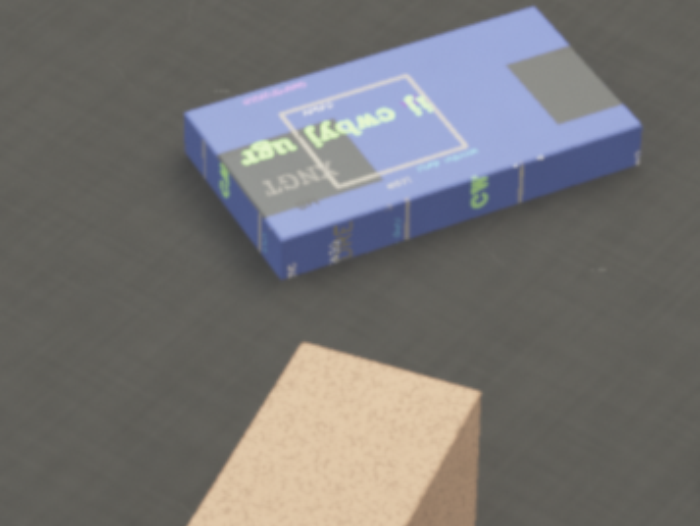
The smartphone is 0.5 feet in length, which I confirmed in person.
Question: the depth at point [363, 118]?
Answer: Around 4.8 feet.

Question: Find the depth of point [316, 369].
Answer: Around 4.2 feet.

